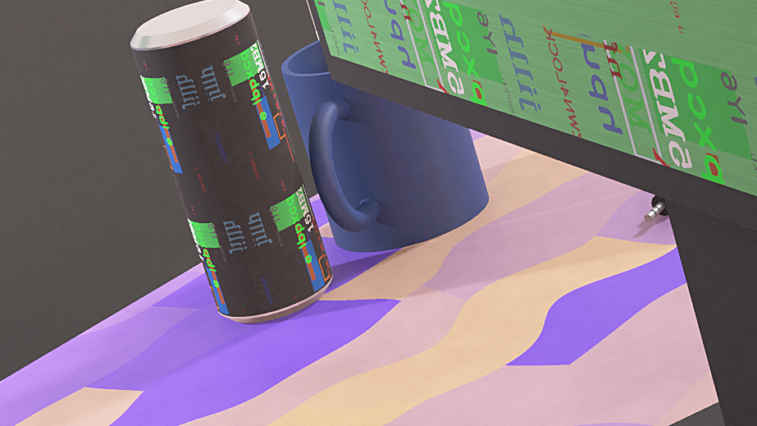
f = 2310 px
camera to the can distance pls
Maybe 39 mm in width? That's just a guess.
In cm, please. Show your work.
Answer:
True size ≈ 5.3 cm
Edges: (174, 180), (291, 142)
Size in pixels = √((291 - 174)² + (180 - 142)²) = 123 px
Distance = focal length × true size / size in pixels = 2310 × 5.3 / 123 = 99.5 cm
